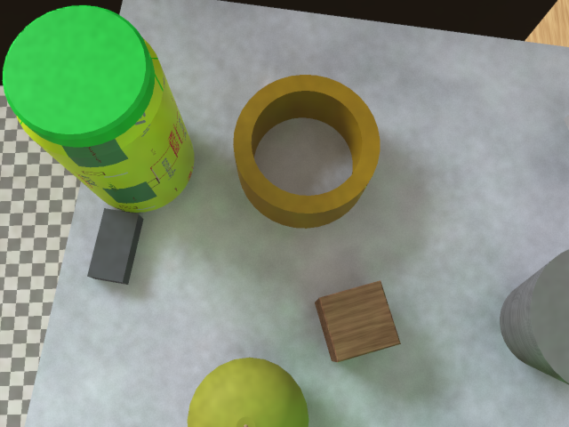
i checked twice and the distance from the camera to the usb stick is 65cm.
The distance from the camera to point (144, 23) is 46cm.
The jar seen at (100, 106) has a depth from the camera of 28cm.
